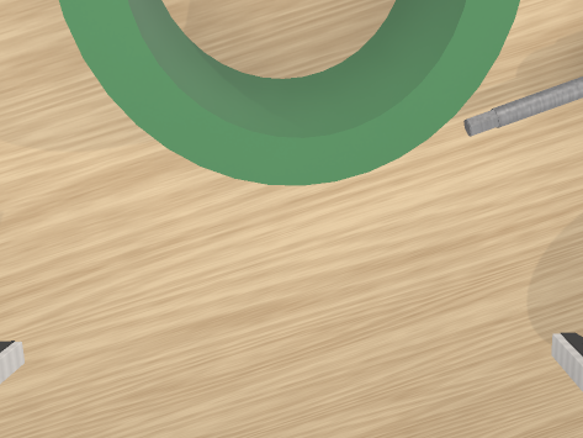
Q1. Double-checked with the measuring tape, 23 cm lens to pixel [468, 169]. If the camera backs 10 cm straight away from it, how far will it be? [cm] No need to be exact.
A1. 33 cm

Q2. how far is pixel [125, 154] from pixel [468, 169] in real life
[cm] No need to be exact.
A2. 14 cm

